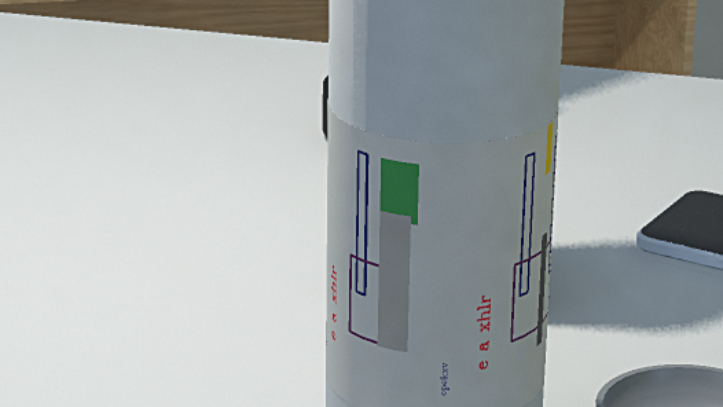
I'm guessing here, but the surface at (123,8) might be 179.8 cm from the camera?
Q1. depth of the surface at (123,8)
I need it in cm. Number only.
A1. 216

